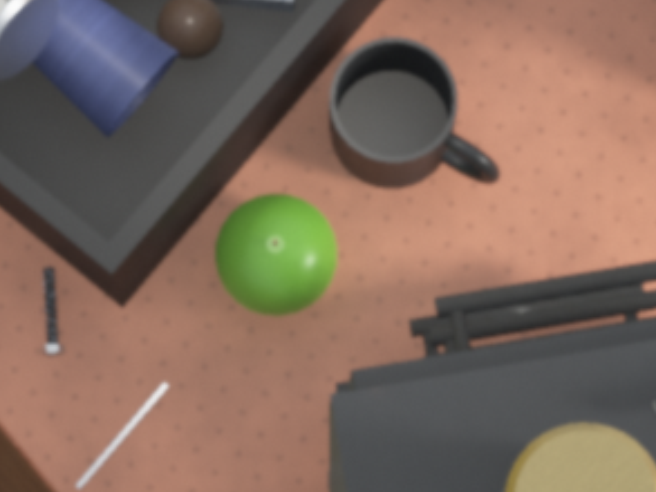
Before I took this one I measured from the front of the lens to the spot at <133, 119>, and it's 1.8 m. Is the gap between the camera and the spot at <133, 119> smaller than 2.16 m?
yep
